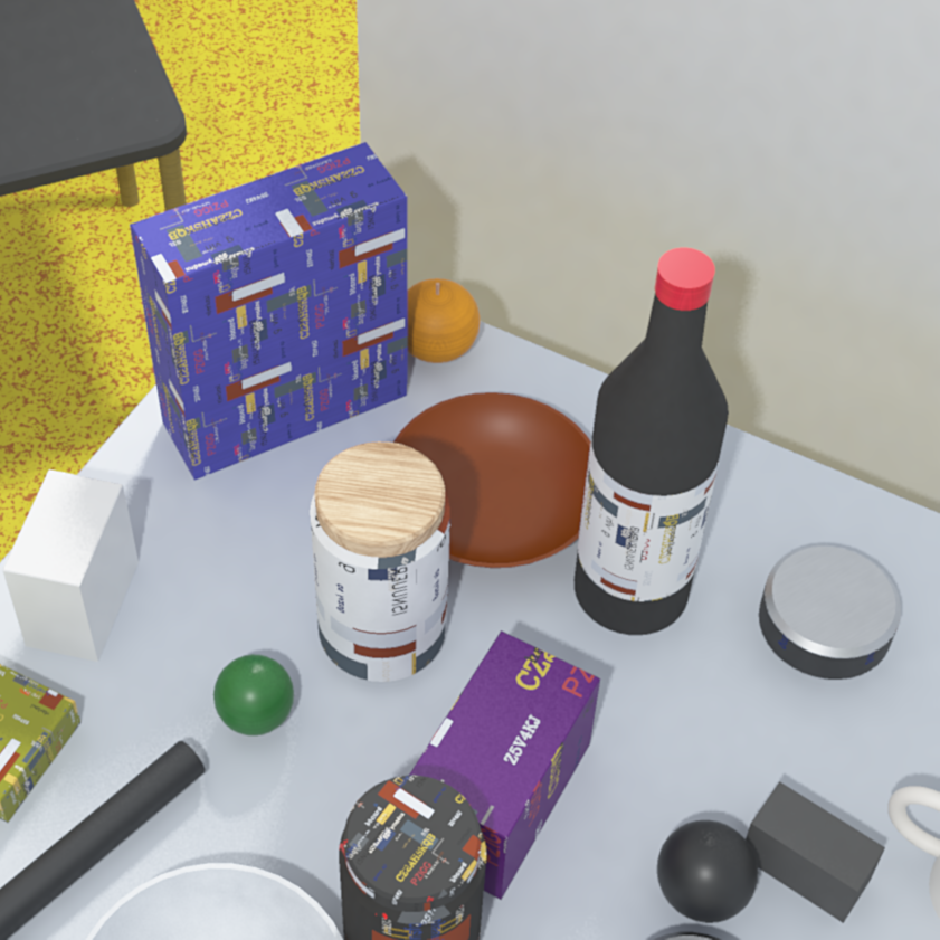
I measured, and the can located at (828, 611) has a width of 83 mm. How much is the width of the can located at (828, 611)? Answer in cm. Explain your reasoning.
Physical size = 8.3 cm (as stated)
Answer: 8.3 cm
